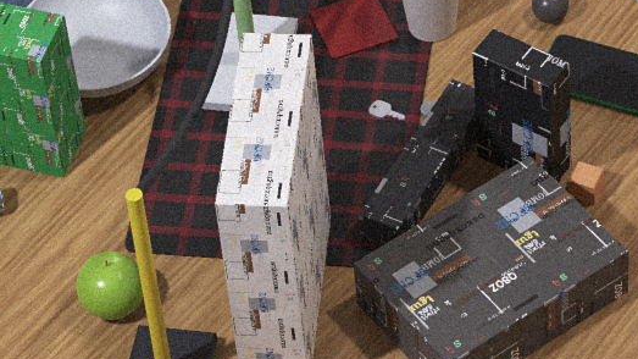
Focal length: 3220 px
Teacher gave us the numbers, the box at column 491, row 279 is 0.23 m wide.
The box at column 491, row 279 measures 0.23 m across.
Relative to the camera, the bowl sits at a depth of 3.44 m.
